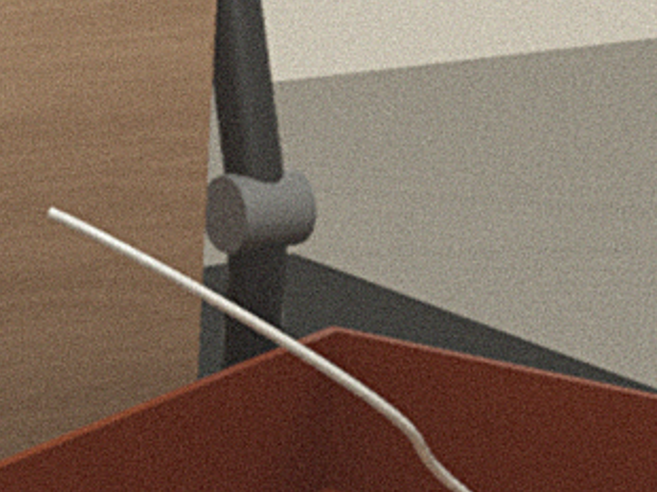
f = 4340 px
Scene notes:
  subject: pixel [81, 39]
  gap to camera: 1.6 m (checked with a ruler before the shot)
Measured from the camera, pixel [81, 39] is 1.6 m away.
